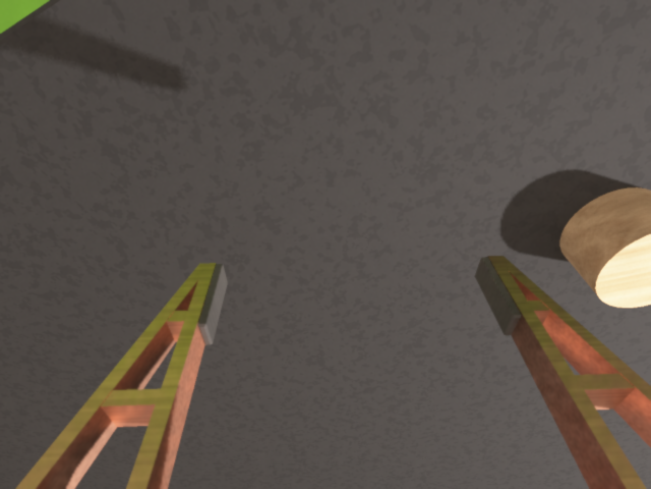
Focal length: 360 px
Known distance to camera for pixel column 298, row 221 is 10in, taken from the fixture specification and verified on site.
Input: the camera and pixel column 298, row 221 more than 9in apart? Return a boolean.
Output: true
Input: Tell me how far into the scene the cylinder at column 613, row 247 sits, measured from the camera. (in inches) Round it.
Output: 9in
